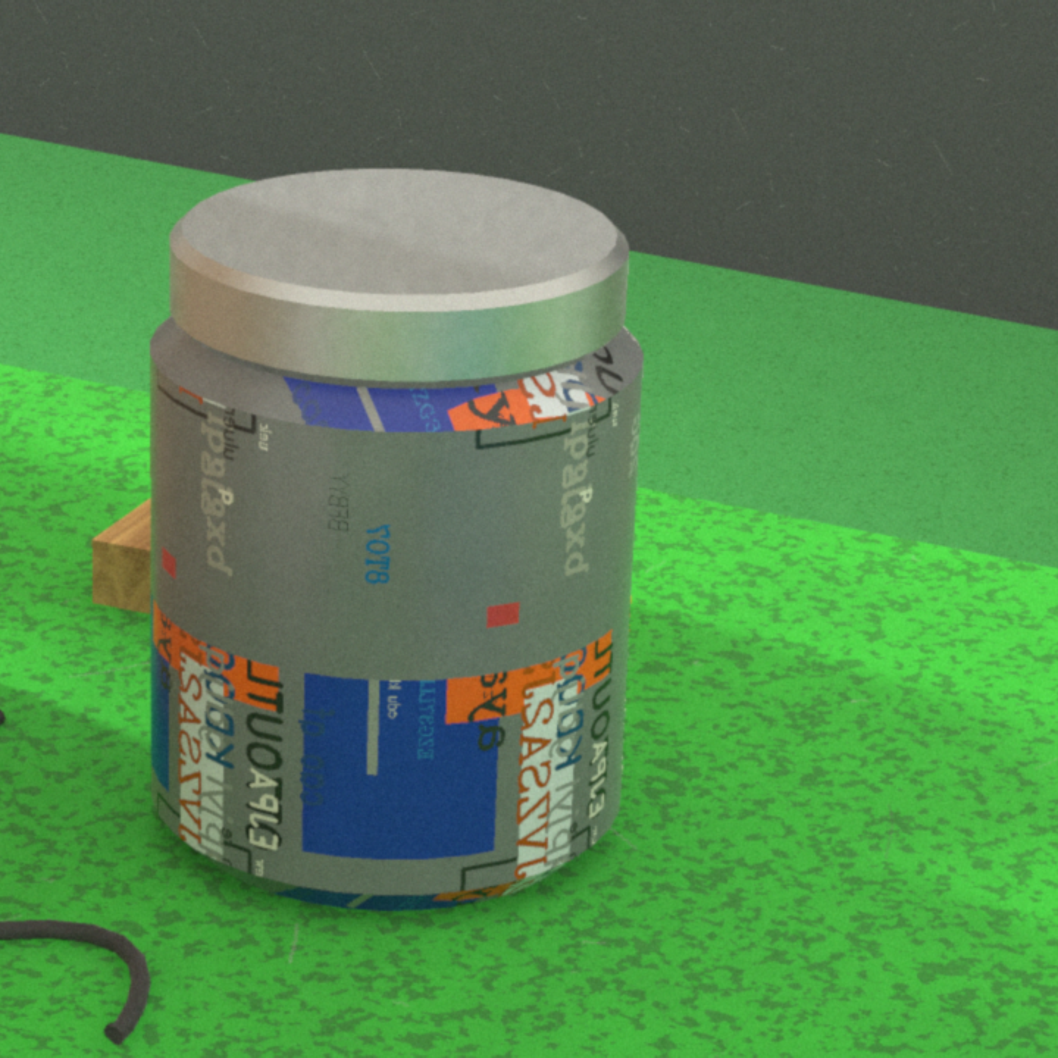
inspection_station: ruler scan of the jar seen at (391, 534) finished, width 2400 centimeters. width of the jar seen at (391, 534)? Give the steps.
2400 centimeters can't be right, so I'll go by the picture.
Distance: about 56.9 cm
Endpoints: (150, 540), (634, 540)
Size in the image = 634 - 150 = 484 px
Focal length: about 3540 px
Actual size = distance * size in the image / focal length = 56.9 * 484 / 3540 = 7.8 cm
